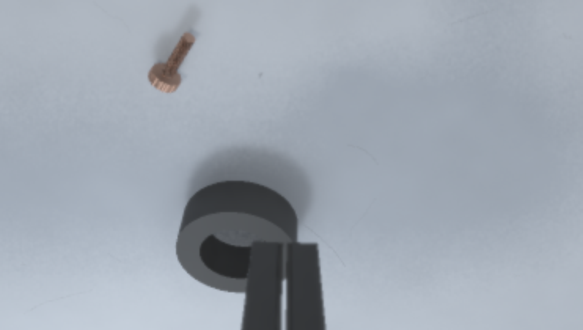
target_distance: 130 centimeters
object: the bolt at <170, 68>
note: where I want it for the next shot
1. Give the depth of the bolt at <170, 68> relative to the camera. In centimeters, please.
Maybe 21.6 centimeters.
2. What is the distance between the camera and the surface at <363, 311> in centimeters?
Somewhere near 31.9 centimeters.
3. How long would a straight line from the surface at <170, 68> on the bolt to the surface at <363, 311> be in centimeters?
It comes to 17.1 centimeters.
